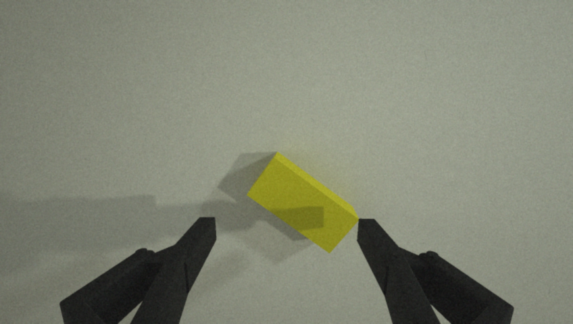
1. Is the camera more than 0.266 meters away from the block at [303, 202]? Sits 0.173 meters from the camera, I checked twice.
nope
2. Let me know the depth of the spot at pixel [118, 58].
0.183 meters
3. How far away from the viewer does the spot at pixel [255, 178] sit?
0.196 meters
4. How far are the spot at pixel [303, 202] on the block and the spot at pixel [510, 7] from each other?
0.183 meters
